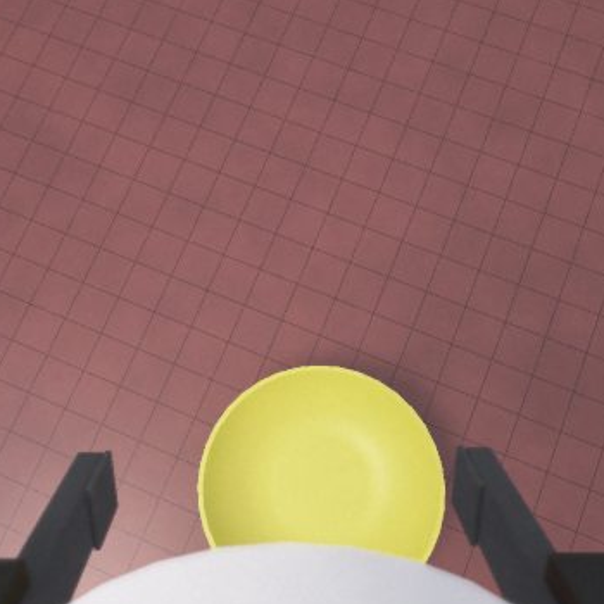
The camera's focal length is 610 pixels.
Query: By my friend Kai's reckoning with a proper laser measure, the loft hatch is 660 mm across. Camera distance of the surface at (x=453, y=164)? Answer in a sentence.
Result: It's about 473 mm away.
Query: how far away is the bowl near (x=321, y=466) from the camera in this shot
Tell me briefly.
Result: Close to 411 mm.
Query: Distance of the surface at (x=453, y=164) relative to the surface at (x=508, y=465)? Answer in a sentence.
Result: They're about 222 mm apart.
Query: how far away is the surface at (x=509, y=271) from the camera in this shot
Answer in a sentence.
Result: It's about 452 mm away.
